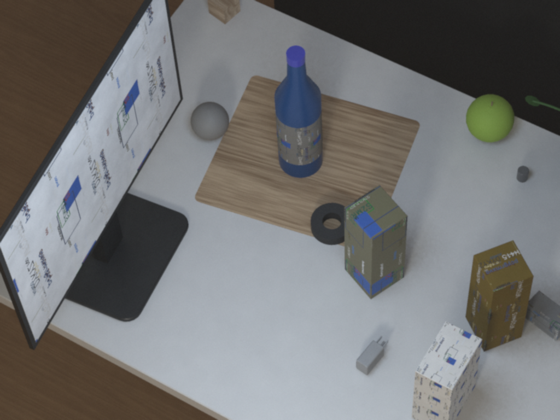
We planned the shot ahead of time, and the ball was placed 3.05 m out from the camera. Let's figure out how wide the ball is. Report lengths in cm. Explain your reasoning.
Distance from the camera = 305.0 cm (given)
Endpoints: (190, 121), (228, 121)
Span in the image = 228 − 190 = 38 px
Focal length ≈ 1590 px
Real span = distance from the camera × span in the image ÷ focal length = 305.0 × 38 ÷ 1590 = 7.3 cm
